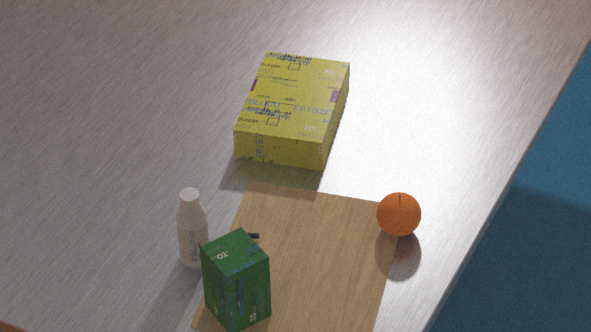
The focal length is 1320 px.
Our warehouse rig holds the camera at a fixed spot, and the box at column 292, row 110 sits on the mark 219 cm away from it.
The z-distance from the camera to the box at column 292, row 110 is 219 cm.
